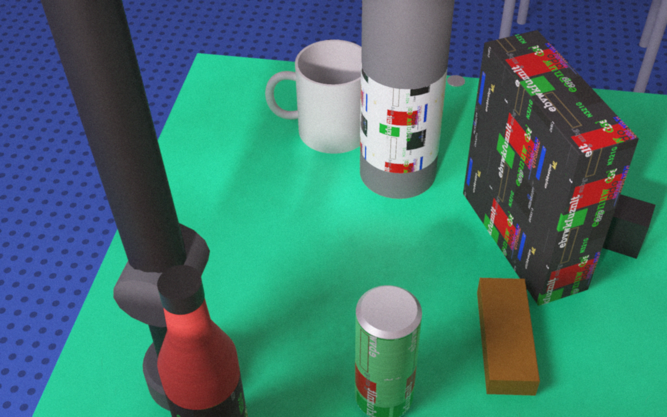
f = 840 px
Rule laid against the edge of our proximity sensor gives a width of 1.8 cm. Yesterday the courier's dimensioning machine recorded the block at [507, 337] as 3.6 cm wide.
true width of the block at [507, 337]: 3.6 cm
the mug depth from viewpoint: 70.6 cm
